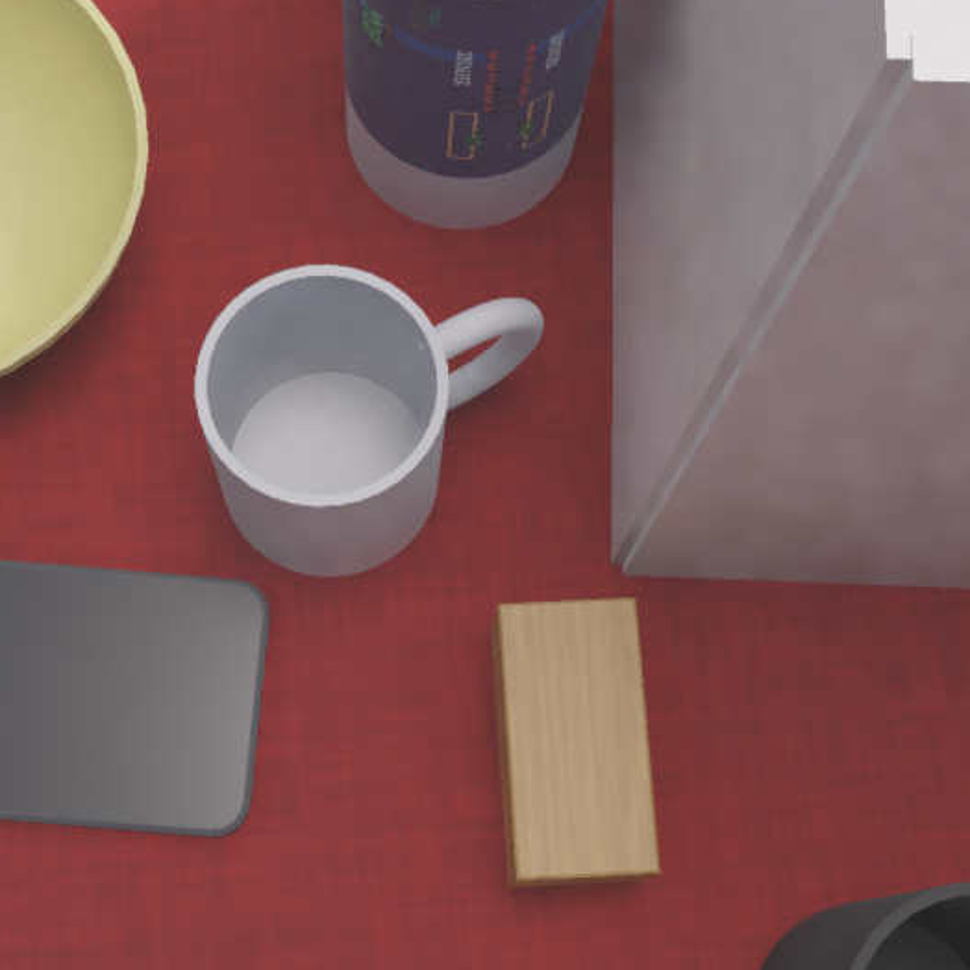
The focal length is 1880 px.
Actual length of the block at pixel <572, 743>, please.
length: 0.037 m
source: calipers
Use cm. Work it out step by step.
Actual size ≈ 3.7 cm (given)
So the length is 3.7 cm.
